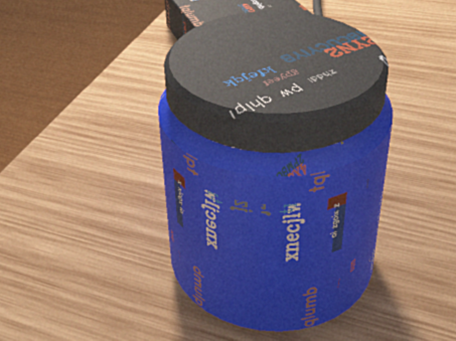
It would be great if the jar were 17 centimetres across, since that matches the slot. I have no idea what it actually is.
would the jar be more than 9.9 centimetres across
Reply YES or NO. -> NO
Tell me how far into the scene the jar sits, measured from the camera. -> Around 20.9 centimetres.
